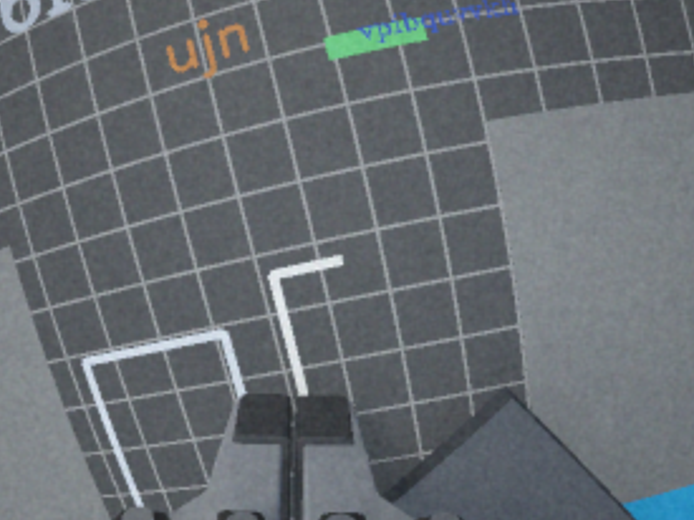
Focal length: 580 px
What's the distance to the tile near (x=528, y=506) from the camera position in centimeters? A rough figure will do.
11cm
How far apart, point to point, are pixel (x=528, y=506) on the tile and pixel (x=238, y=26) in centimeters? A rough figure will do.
12cm
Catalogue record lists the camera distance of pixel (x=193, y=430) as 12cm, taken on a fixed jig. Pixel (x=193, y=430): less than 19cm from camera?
yes
